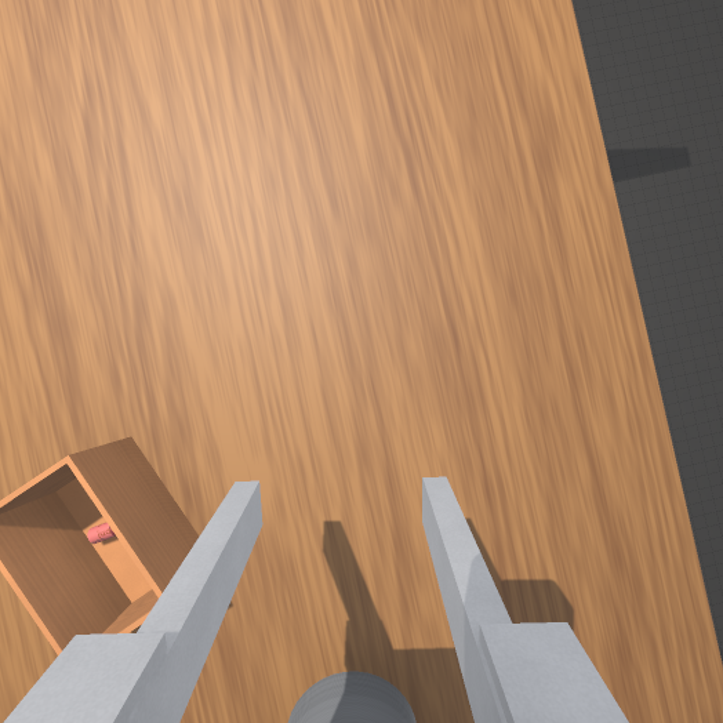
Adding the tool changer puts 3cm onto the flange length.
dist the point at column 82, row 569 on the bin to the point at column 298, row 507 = 14cm
